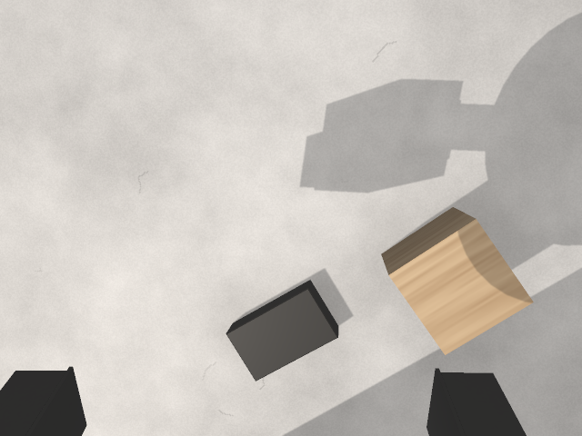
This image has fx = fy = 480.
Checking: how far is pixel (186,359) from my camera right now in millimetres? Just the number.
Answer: 237
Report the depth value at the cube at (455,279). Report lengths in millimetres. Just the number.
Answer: 179
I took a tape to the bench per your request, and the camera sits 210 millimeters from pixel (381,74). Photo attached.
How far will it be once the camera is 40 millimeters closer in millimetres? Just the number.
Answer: 170
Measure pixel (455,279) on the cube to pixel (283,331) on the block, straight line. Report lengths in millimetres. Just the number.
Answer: 79
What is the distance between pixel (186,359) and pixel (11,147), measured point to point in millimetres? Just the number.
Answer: 135
